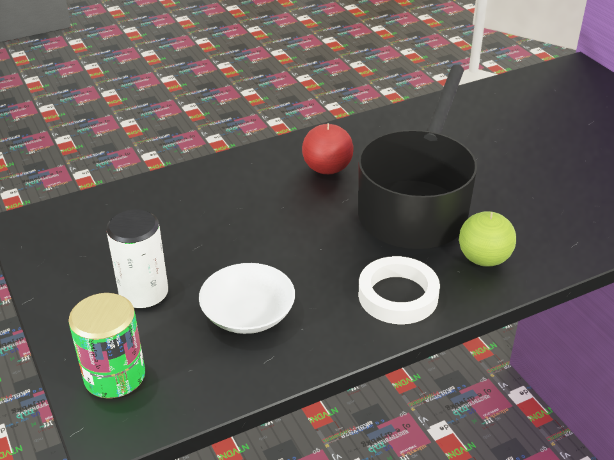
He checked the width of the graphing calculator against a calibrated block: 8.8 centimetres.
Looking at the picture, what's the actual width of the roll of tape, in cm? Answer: 10.4 cm wide.
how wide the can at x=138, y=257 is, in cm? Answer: About 6.5 cm.
